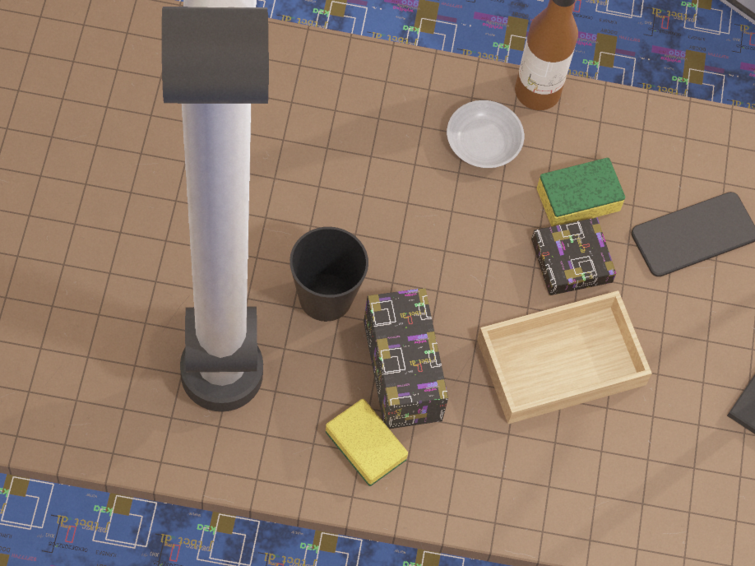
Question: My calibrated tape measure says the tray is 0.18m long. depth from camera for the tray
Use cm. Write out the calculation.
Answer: True size = 18.0 cm (as stated)
Edge pixels: (491, 376), (636, 336)
Size in pixels = sqrt((636 - 491)^2 + (376 - 336)^2) = 150 px
Focal length: about 1930 px
Depth = focal length * true size / size in pixels = 1930 * 18.0 / 150 = 231.6 cm
